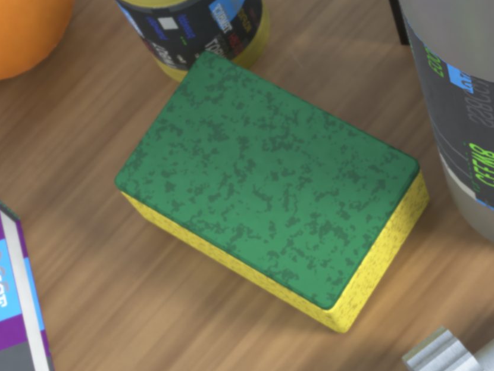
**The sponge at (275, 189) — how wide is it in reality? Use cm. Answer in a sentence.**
I'd estimate 7 cm.

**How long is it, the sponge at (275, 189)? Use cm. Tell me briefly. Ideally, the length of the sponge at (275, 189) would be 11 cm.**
Estimated 10.3 cm.

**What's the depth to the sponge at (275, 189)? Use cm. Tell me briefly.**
About 48.9 cm.

